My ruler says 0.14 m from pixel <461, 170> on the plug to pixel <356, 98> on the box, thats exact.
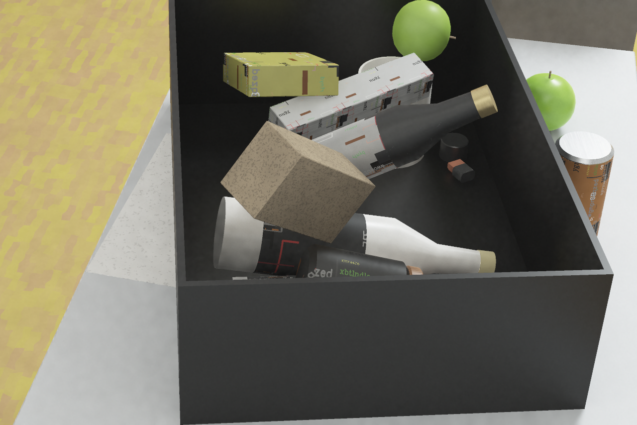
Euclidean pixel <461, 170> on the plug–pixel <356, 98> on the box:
0.14 m
